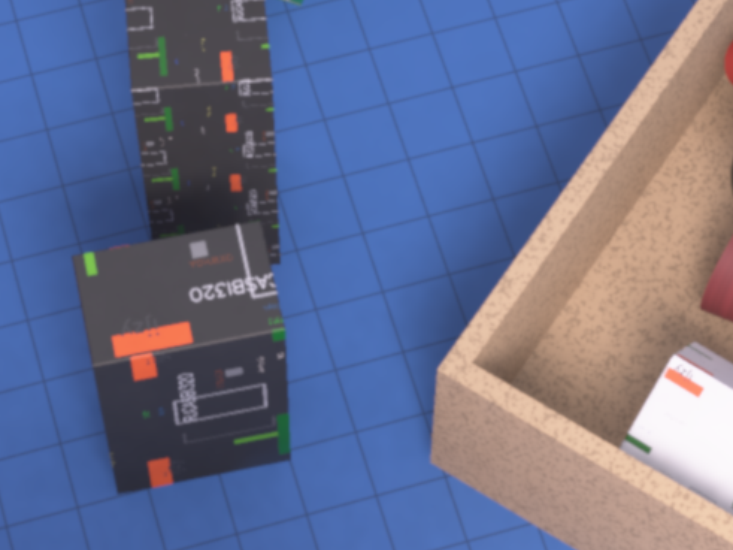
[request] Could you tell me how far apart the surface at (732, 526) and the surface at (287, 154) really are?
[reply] approximately 0.38 m
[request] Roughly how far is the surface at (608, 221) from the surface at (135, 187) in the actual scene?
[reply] approximately 0.28 m
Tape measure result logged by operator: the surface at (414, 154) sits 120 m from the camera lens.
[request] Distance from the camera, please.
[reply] That 120 m doesn't fit this picture. I'd estimate 1.54 m.
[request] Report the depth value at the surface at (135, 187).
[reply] approximately 1.53 m
